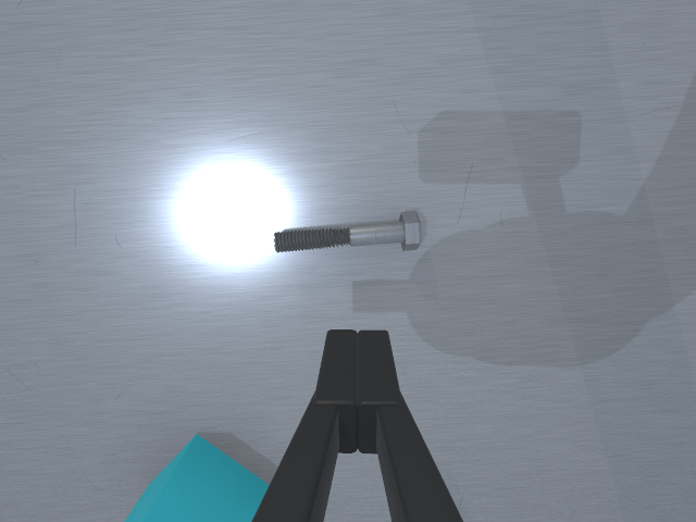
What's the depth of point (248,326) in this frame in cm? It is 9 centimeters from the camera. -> That's 9 centimeters.
